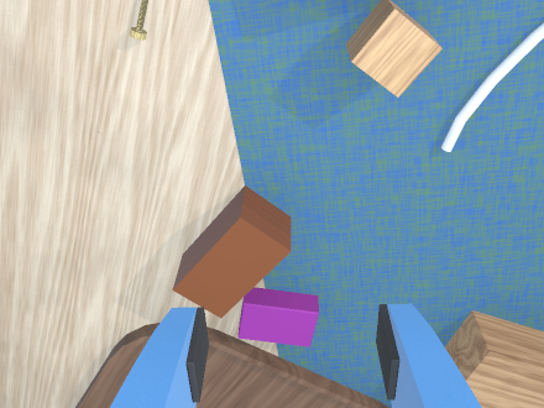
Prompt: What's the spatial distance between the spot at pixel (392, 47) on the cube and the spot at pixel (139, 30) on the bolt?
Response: 0.11 m

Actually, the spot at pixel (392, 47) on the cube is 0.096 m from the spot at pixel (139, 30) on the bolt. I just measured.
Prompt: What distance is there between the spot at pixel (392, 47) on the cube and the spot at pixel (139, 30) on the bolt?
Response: 0.096 m

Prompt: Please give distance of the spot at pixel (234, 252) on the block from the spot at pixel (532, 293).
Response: 0.159 m

